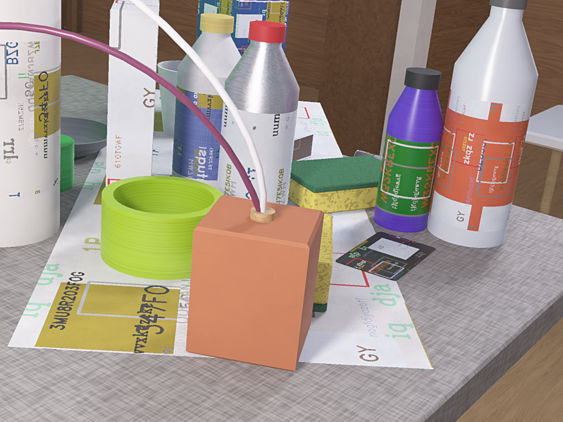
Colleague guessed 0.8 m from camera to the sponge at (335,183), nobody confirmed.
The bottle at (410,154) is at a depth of 0.73 m.
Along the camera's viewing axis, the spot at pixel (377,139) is 3.063 m out.
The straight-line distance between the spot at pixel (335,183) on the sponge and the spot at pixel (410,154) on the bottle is 0.08 m.
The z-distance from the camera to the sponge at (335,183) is 0.775 m.
